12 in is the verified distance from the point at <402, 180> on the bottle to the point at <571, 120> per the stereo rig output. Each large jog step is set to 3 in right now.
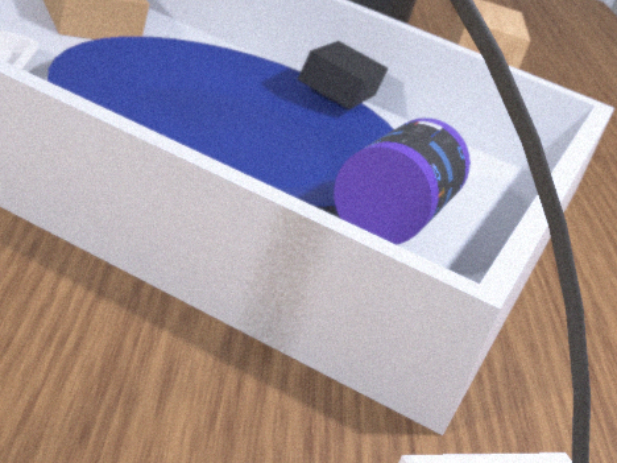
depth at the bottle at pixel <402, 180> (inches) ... 22.2
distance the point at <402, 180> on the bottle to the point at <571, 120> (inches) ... 12
